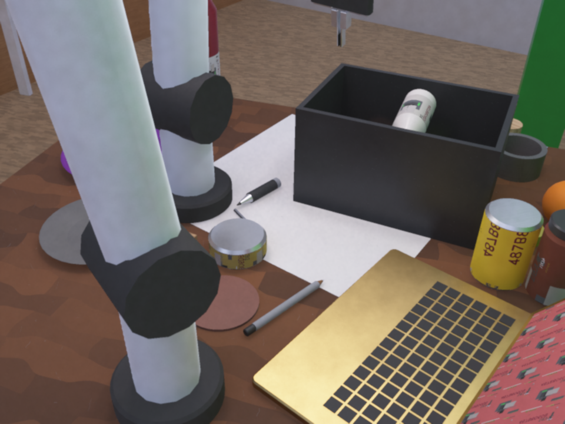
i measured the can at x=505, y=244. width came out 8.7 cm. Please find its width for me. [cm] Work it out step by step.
Real size = 8.7 cm (from the question)
There's nothing to calculate: the width is 8.7 cm.
